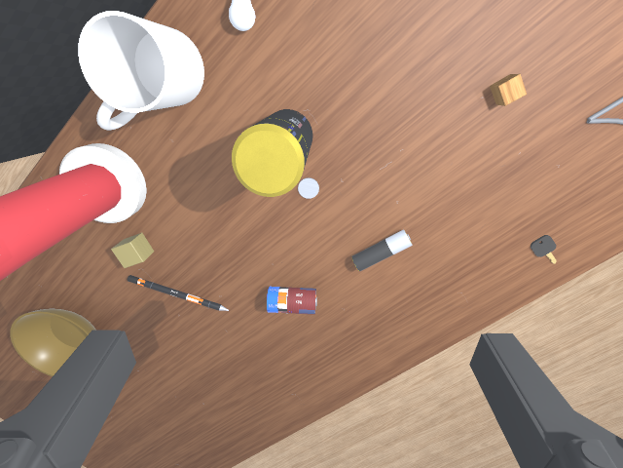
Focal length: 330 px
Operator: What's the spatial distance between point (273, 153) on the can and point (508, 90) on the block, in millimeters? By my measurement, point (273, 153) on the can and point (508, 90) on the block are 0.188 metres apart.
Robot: 188 mm
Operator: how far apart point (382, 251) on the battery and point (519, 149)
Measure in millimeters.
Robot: approximately 142 mm
